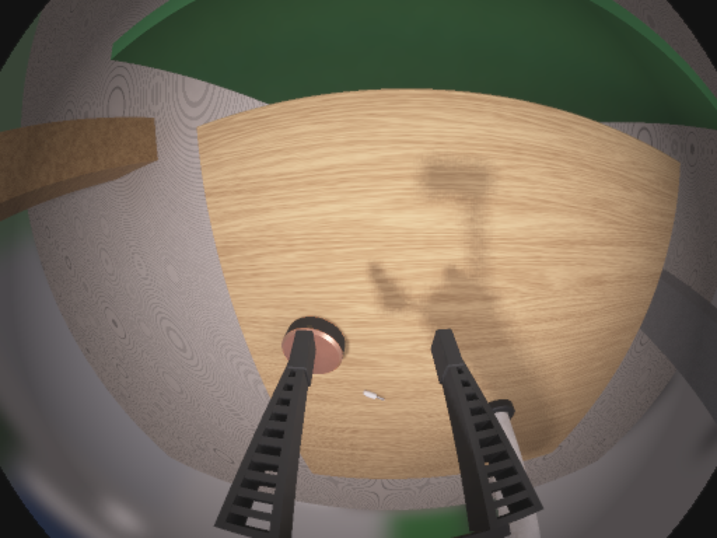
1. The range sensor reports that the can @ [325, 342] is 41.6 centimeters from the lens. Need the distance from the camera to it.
41.6 centimeters.
